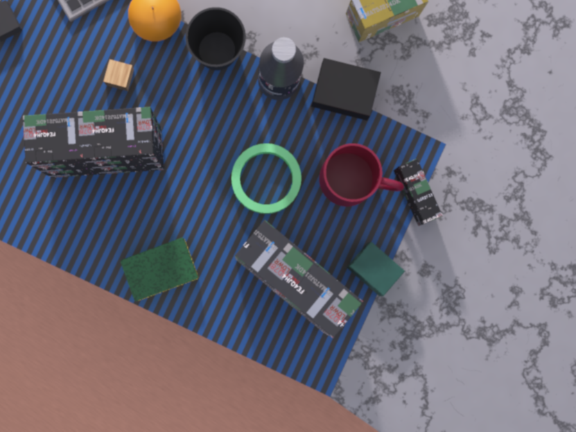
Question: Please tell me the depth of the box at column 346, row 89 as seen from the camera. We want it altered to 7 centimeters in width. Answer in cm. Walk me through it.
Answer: Real size ~ 8.4 cm
Edges: (316, 82), (374, 96)
Apparent size = sqrt((374 - 316)**2 + (96 - 82)**2) = 60 px
Focal length ~ 1220 px
Depth = focal length * real size / apparent size = 1220 * 8.4 / 60 = 170.8 cm
